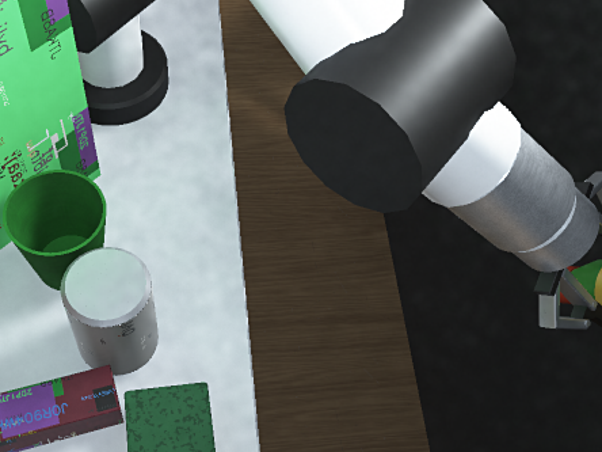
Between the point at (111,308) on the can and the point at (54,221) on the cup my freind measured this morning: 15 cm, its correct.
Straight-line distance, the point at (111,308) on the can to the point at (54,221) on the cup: 15 cm.
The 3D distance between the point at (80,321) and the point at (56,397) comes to 7.3 cm.
